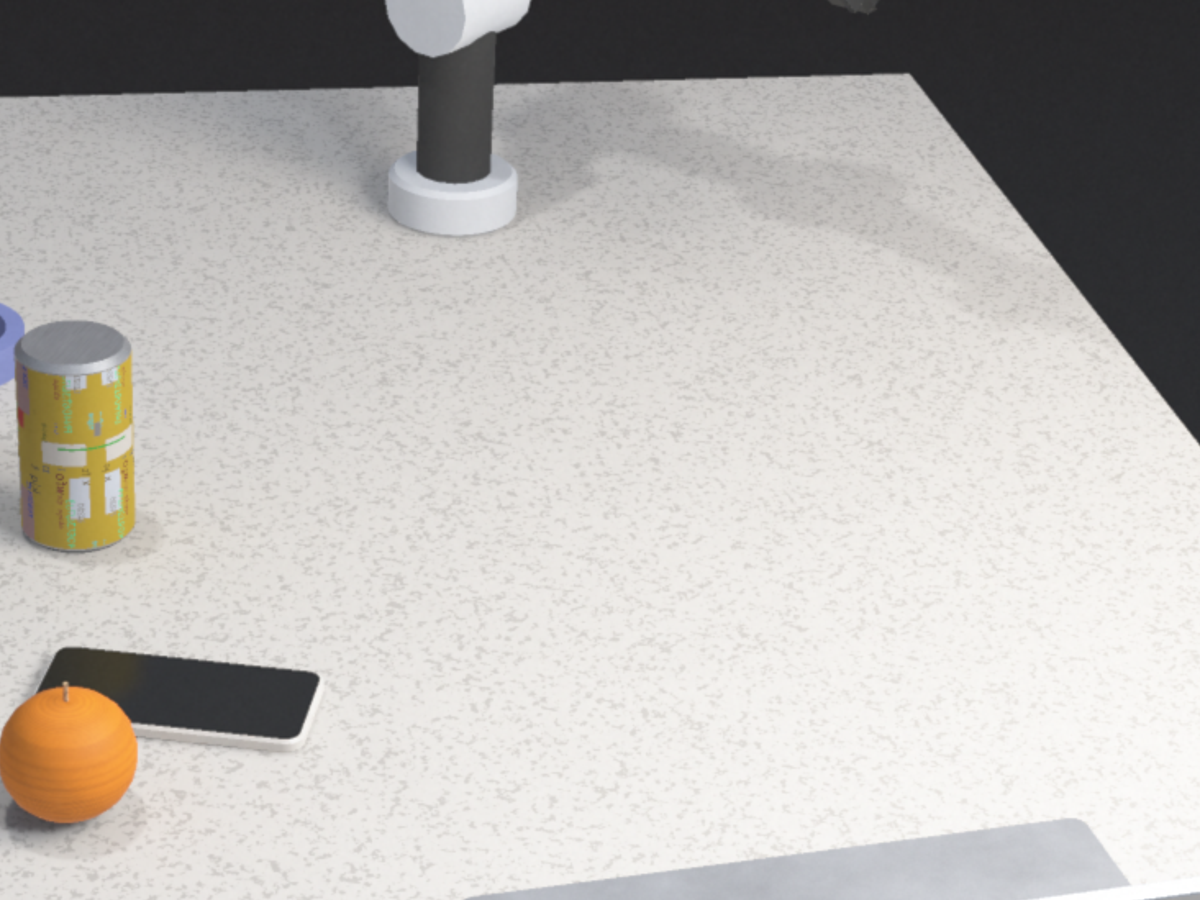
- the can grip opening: 6 centimeters
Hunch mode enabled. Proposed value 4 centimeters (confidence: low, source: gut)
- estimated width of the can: 6 centimeters
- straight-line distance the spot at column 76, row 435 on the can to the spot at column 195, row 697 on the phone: 19 centimeters
